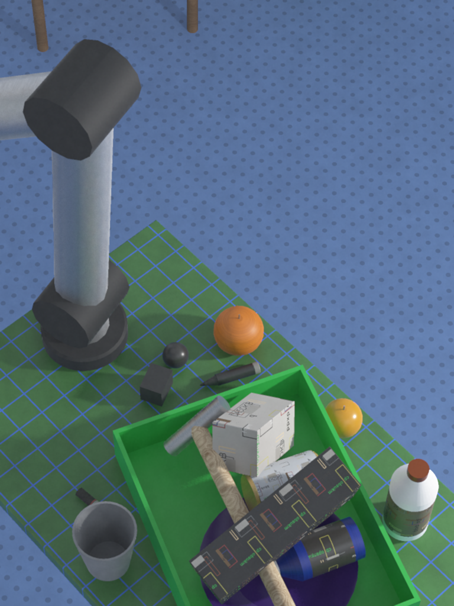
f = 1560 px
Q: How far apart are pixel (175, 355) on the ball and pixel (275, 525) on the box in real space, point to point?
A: 0.44 m
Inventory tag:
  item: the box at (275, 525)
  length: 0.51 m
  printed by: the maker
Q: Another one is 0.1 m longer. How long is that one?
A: 0.61 m
